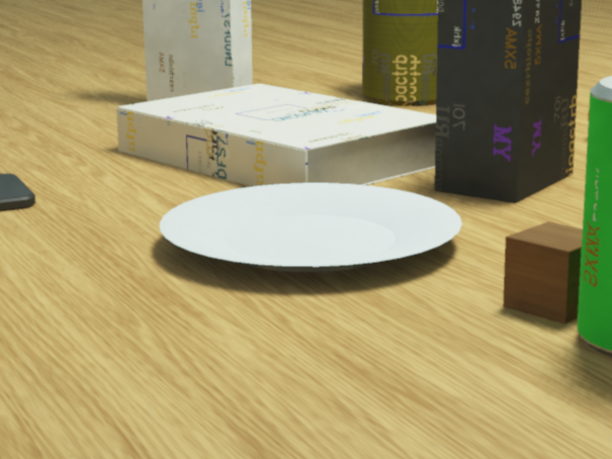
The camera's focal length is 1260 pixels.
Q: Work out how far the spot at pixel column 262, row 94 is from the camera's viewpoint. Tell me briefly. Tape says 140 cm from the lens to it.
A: Based on your figure, 140 cm.
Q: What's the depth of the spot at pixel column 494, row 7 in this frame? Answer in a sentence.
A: That's 109.4 cm.
